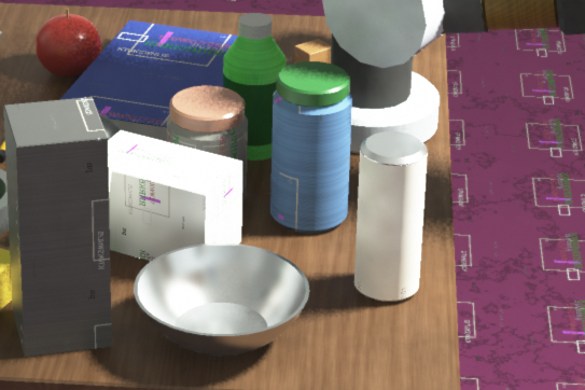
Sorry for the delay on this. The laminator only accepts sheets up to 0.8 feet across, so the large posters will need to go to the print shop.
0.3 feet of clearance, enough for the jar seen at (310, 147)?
Yep
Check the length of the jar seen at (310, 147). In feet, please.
0.5 feet
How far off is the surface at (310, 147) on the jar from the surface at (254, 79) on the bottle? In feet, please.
0.5 feet
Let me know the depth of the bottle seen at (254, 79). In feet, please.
6 feet
